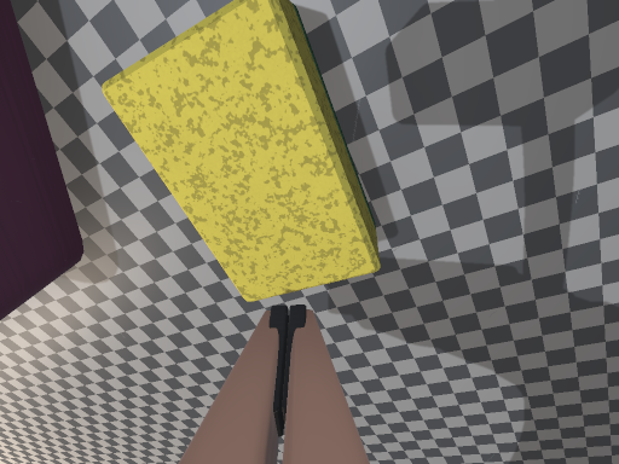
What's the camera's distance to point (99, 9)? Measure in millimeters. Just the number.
101
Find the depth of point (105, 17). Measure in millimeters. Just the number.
102
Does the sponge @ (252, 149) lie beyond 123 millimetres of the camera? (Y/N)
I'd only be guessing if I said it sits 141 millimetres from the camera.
N
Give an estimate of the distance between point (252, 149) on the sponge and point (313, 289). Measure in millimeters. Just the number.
90
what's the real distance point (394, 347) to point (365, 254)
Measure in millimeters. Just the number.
96
